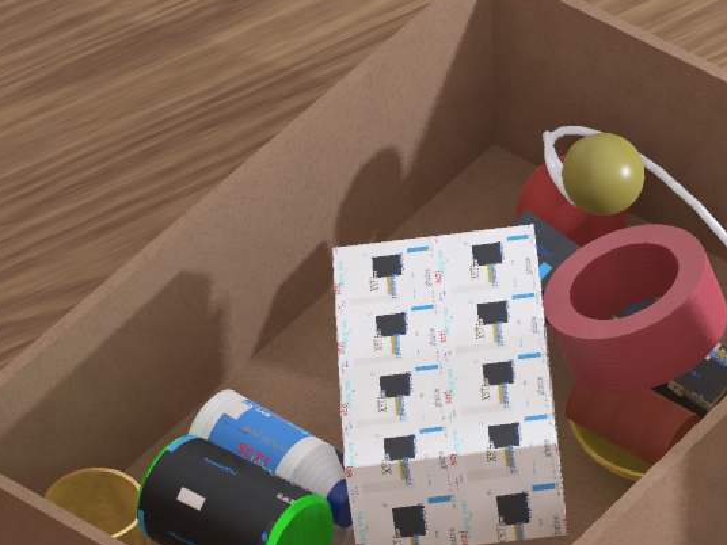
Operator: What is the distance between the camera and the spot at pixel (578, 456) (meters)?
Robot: The spot at pixel (578, 456) sits about 3.84 m away.
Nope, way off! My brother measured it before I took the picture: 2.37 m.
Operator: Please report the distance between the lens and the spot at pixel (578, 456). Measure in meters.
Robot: 2.37 m, as you mentioned.
